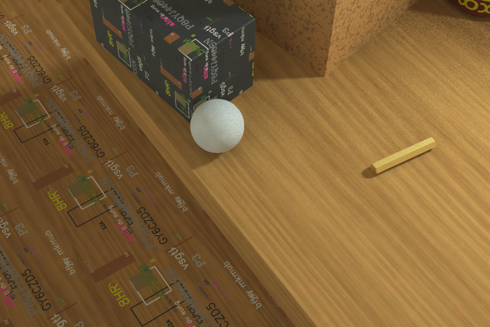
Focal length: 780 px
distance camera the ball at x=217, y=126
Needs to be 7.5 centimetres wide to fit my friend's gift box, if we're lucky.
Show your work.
Real span ≈ 3.9 cm
Edges: (190, 126), (243, 126)
Span in pixels = 243 - 190 = 53 px
Depth = focal length * real span / span in pixels = 780 * 3.9 / 53 = 57.4 cm
